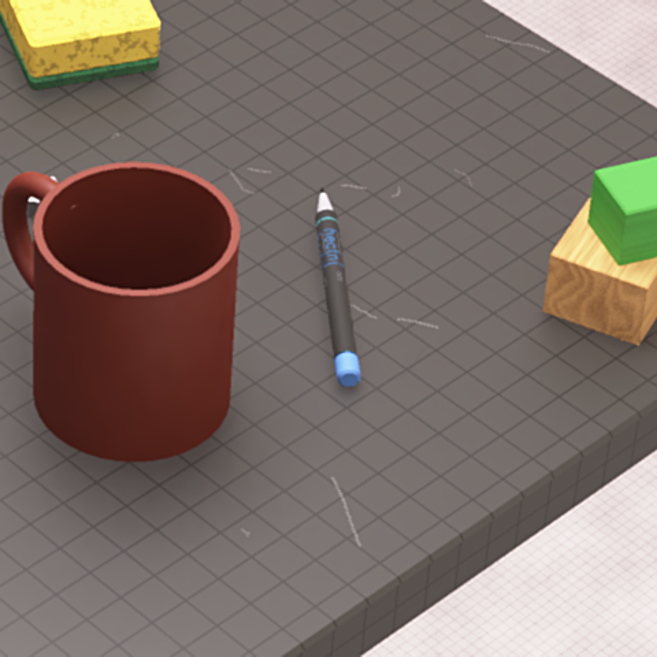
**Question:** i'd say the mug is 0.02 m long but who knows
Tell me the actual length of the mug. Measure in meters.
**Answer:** The true length of the mug, not its pixel size, is 0.11 m.

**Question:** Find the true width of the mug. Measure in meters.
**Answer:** The span of the mug from edge to edge is 0.07 m.

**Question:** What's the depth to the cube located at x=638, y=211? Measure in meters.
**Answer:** The cube located at x=638, y=211 sits 1.3 m from the camera.

